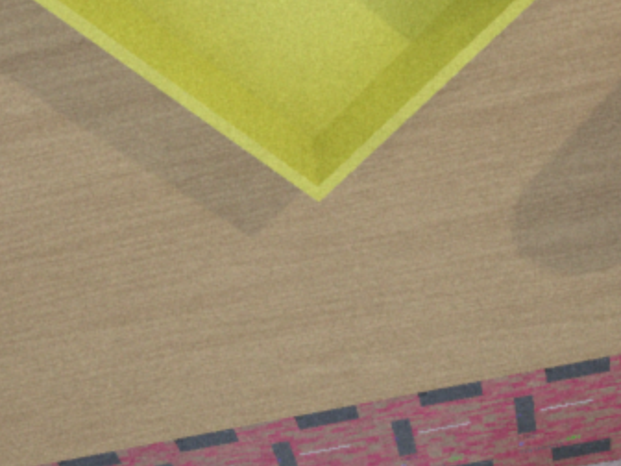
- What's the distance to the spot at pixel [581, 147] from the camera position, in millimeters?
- The spot at pixel [581, 147] is at a depth of 446 mm.
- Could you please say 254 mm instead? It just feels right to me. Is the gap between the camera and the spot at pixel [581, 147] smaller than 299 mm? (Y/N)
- N.
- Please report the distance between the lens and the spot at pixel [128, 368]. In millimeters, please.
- Relative to the camera, the spot at pixel [128, 368] sits at a depth of 531 mm.
